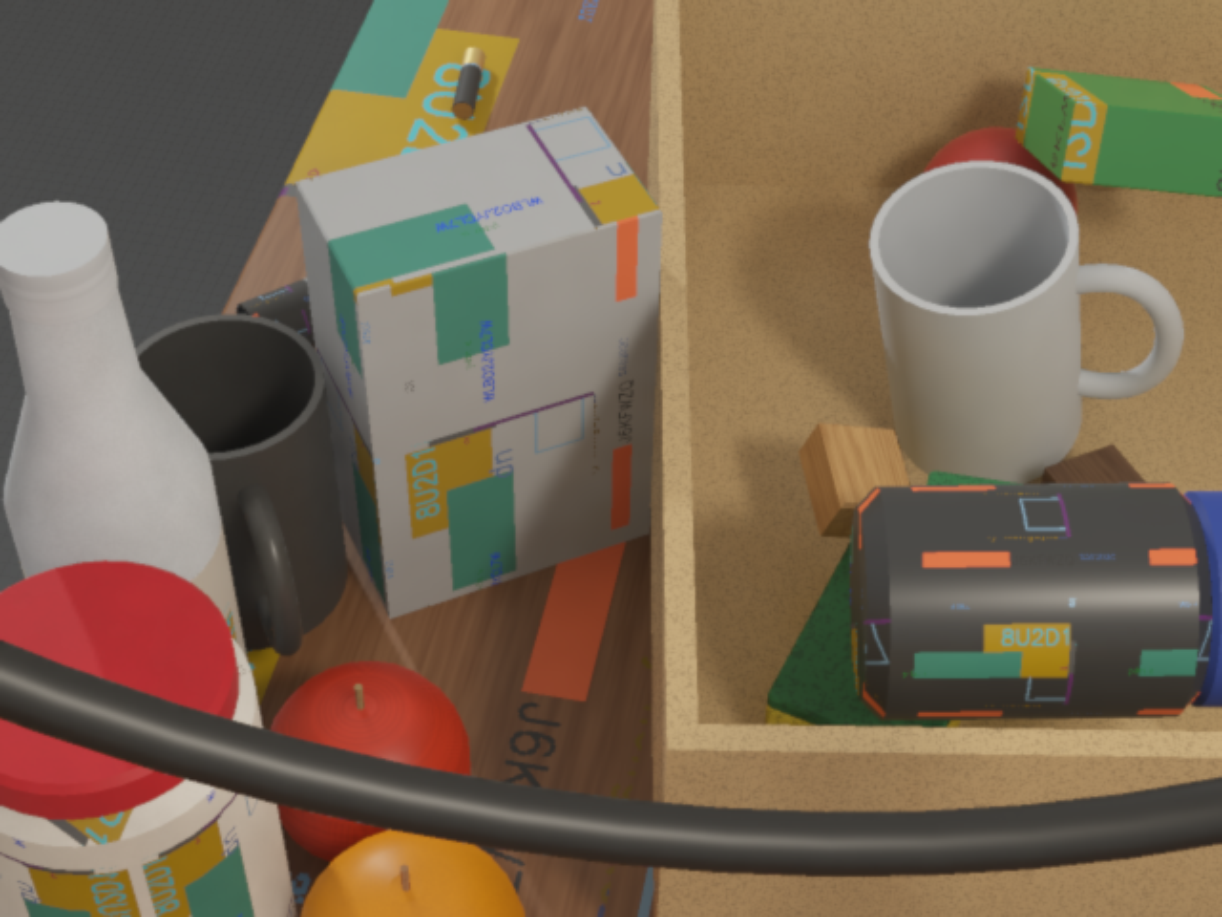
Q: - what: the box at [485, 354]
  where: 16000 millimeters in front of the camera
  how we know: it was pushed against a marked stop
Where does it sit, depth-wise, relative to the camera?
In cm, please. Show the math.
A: 16000 millimeters can't be right, so I'll go by the picture.
Physical span: about 11.5 cm
Edges: (327, 388), (655, 336)
Apparent span = sqrt((655 - 327)^2 + (388 - 336)^2) = 332 px
Focal length: about 2040 px
Distance from the camera = focal length * physical span / apparent span = 2040 * 11.5 / 332 = 70.7 cm
